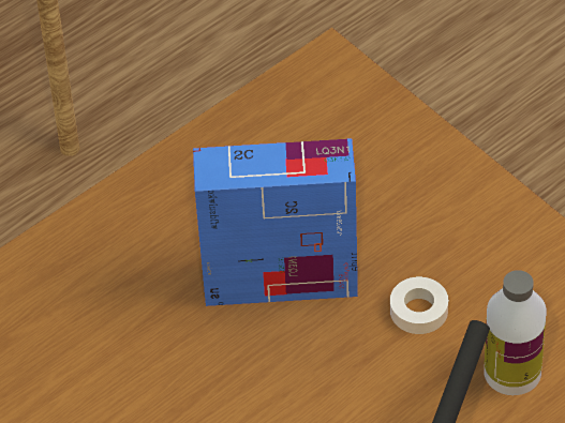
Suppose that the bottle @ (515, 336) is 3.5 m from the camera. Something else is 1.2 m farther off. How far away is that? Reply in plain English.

That comes to 4.7 m.

